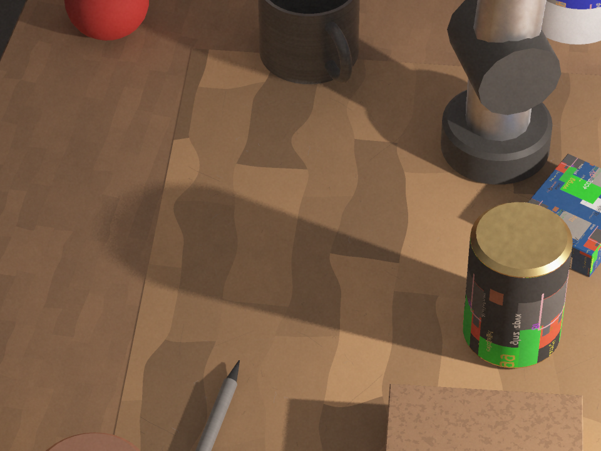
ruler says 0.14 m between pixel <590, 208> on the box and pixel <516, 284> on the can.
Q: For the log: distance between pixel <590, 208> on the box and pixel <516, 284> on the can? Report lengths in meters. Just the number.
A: 0.14
